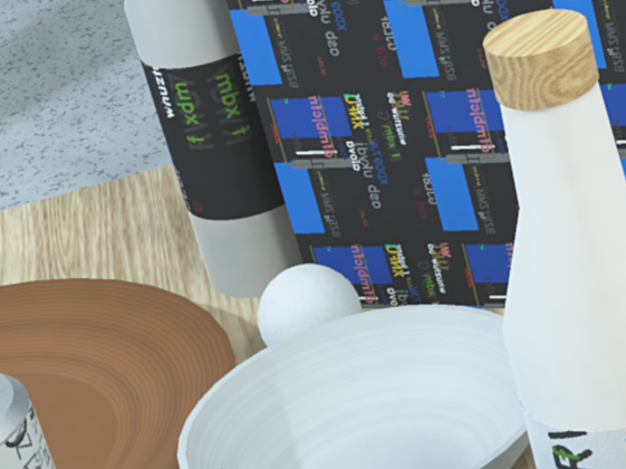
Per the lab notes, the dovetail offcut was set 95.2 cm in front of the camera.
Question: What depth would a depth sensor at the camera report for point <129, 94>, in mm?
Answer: Around 1347mm.

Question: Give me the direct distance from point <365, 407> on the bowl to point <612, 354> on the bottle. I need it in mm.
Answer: Around 275mm.

